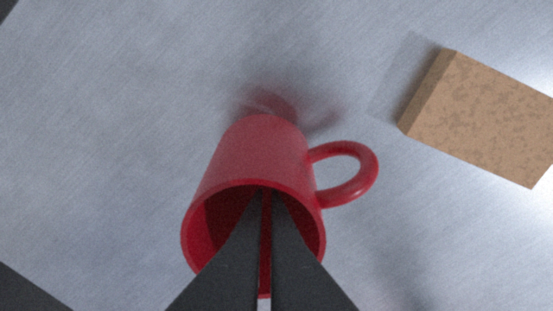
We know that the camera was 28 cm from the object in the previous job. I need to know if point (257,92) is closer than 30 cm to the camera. yes
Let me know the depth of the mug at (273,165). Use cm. 17 cm
